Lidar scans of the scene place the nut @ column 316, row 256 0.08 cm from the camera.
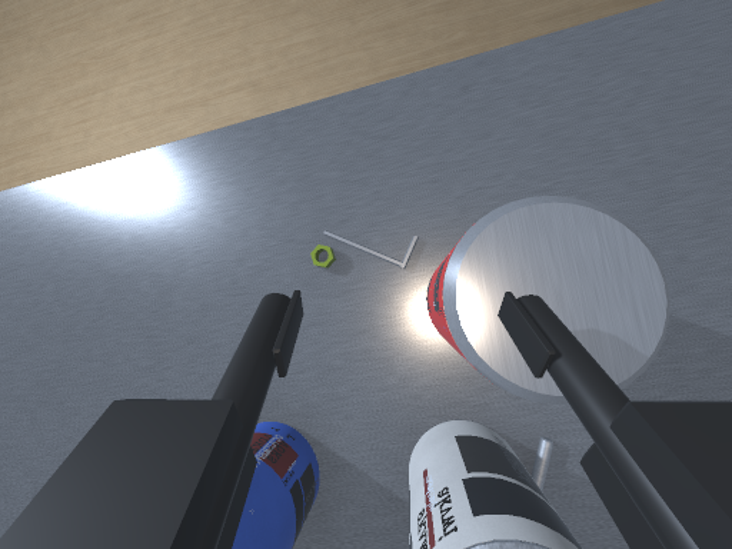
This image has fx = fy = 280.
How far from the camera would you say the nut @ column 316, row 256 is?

I think there's been a mix-up: it looks like 22.2 cm, not 0.08 cm.

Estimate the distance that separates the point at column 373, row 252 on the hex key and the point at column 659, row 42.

25.5 cm

